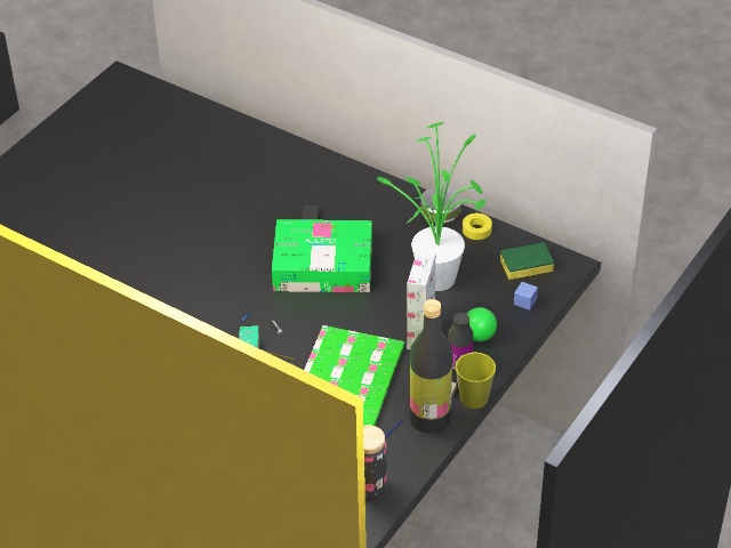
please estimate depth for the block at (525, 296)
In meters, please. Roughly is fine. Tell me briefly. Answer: 3.4 m.
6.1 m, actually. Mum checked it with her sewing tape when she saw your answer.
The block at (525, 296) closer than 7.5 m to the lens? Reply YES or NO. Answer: YES
